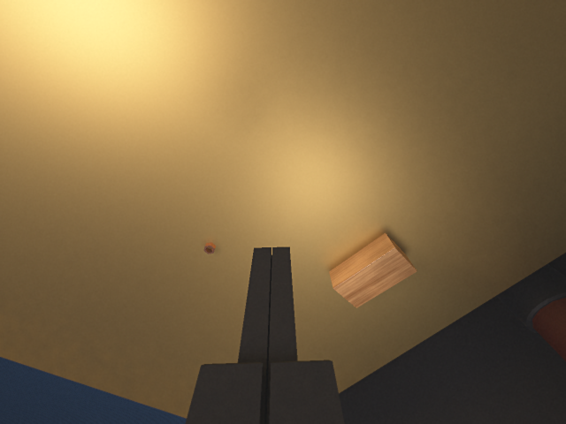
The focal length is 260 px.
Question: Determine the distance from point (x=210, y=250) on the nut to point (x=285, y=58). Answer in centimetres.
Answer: I get 23.4cm.

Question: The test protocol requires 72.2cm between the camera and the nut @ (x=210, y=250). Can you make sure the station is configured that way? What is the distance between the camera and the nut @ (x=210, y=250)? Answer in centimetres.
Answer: Around 33.3cm.

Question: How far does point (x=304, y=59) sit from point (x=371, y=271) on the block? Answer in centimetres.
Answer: ~24.3cm

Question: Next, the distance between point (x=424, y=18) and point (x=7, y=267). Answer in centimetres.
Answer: About 56.1cm, straight-line.

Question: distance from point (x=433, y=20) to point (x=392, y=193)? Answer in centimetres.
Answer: Around 16.3cm, point to point.

